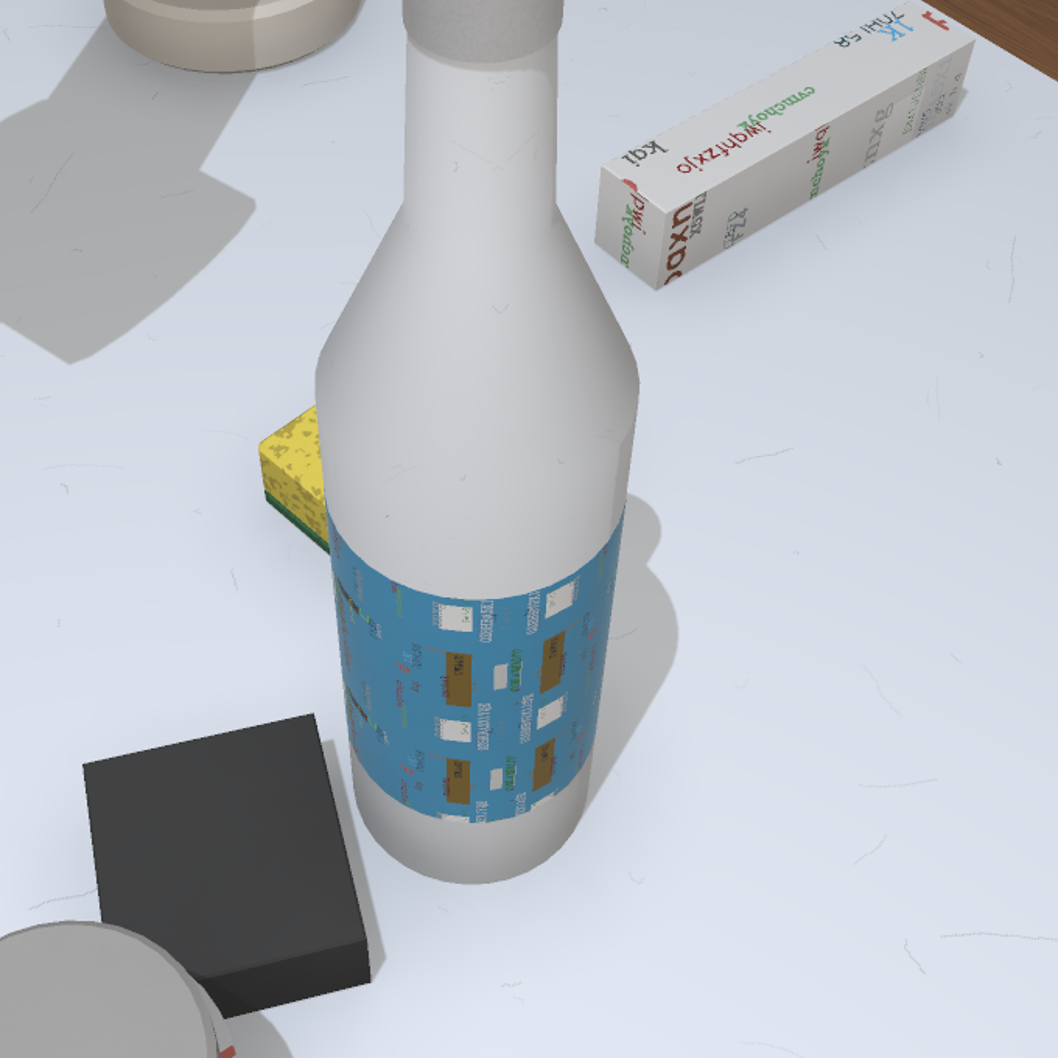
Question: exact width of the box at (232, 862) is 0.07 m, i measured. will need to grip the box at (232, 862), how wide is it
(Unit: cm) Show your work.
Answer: True span ≈ 7.0 cm (your figure)
There's nothing to calculate: the width is 7.0 cm.
